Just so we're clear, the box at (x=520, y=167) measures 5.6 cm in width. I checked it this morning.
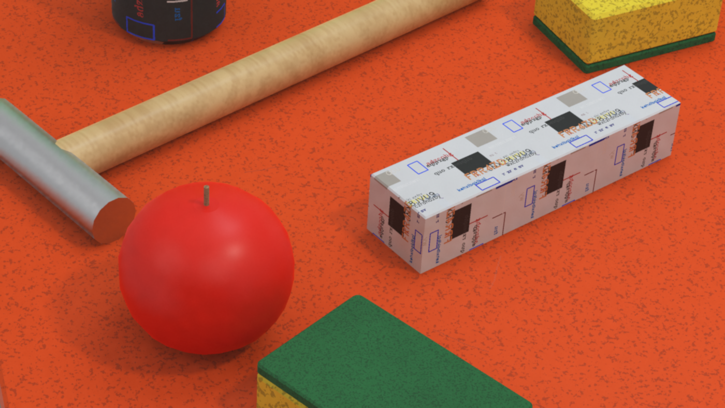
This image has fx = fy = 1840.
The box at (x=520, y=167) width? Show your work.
Actual size ≈ 5.6 cm, as given
So the width is 5.6 cm.
